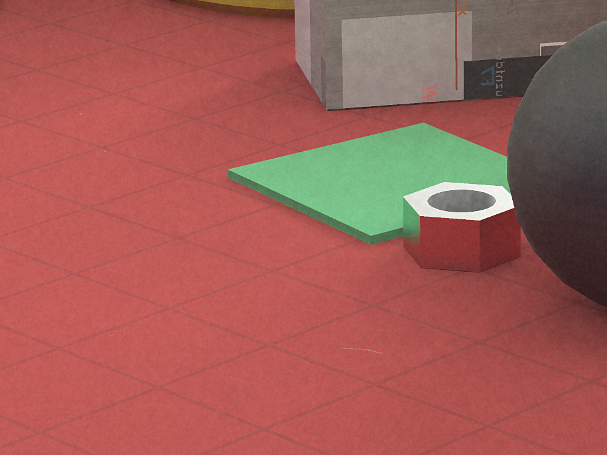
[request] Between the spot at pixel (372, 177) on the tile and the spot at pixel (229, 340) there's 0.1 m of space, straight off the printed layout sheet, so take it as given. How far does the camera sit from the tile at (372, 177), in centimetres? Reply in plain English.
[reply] The camera is separated from the tile at (372, 177) by 75.7 cm.
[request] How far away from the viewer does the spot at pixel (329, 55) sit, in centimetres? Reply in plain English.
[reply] Relative to the camera, the spot at pixel (329, 55) sits at a depth of 80.6 cm.
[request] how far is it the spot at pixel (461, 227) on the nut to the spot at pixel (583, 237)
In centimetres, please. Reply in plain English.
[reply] The vector from the spot at pixel (461, 227) on the nut to the spot at pixel (583, 237) has a length of 5.4 cm.
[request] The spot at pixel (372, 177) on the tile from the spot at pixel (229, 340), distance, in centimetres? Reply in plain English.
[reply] A straight line from the spot at pixel (372, 177) on the tile to the spot at pixel (229, 340) would be 10 cm long.
